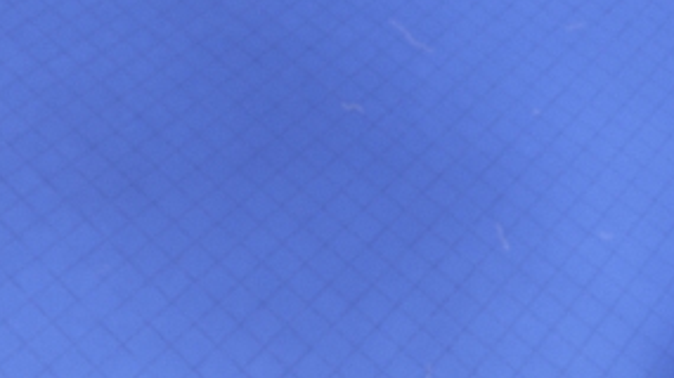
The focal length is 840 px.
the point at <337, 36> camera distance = 32.5 centimetres
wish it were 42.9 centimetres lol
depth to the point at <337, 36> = 32.5 centimetres
